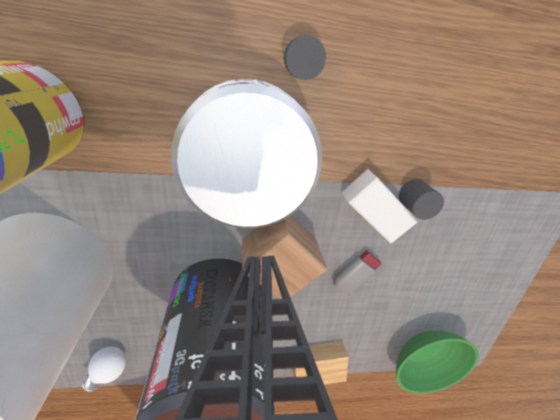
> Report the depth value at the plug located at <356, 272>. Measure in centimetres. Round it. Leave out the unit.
25
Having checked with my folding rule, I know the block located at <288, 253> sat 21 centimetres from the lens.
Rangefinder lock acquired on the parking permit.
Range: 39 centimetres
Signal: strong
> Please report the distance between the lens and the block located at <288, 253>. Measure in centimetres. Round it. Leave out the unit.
21
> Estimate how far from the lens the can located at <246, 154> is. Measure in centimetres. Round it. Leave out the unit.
18
